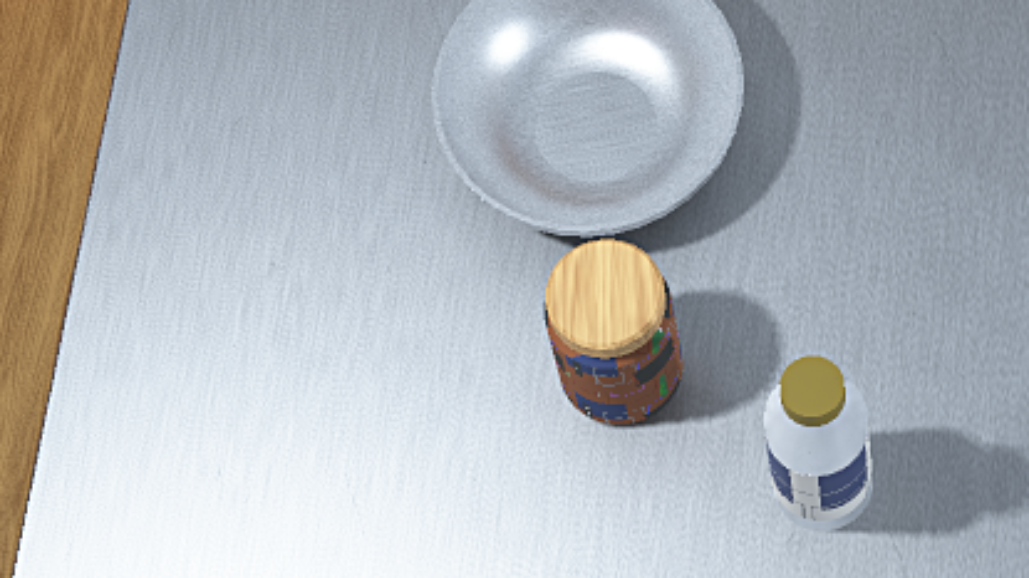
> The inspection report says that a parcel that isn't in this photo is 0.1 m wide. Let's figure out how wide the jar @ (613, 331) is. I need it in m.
approximately 0.06 m
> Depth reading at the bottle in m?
approximately 1.9 m
